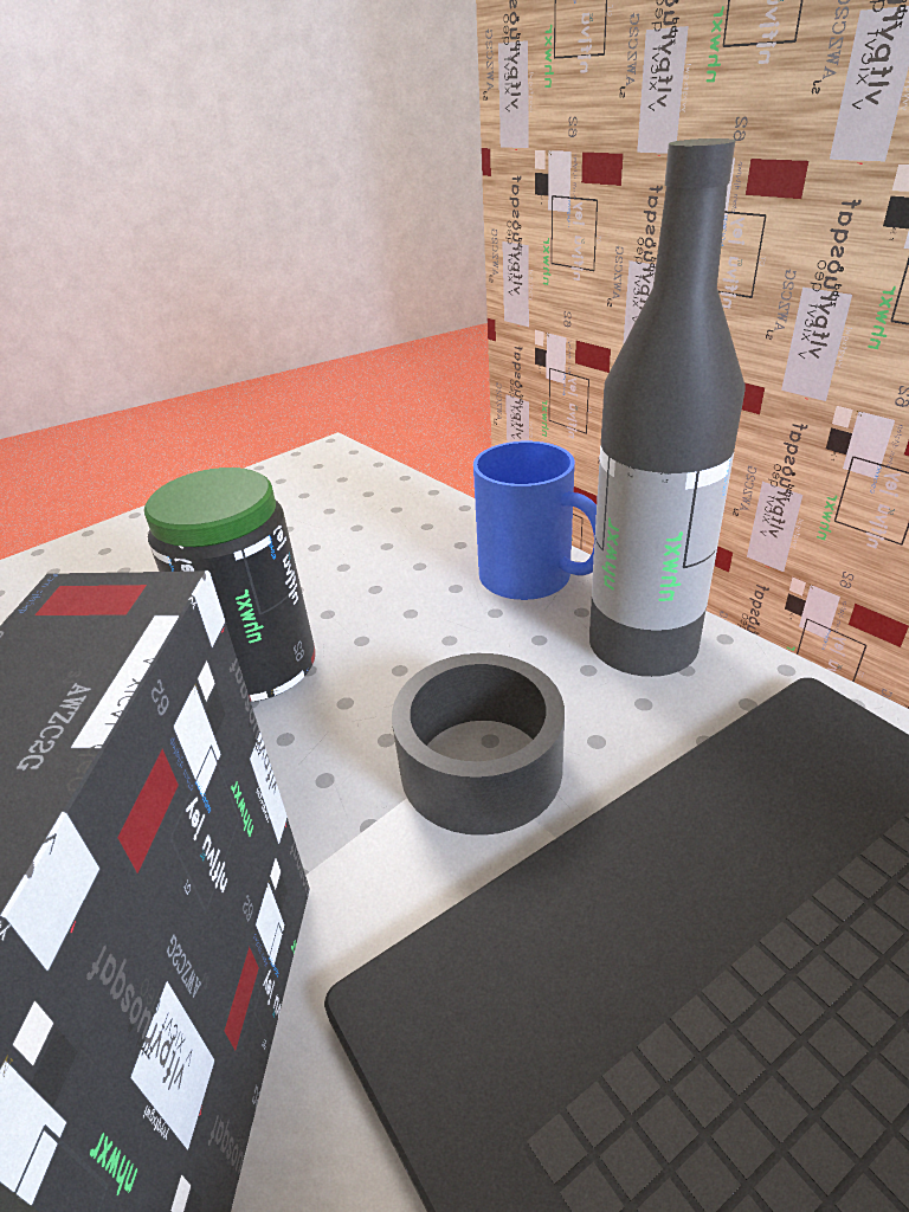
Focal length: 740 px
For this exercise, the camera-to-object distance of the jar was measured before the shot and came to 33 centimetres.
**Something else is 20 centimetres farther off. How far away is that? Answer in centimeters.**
53 centimetres

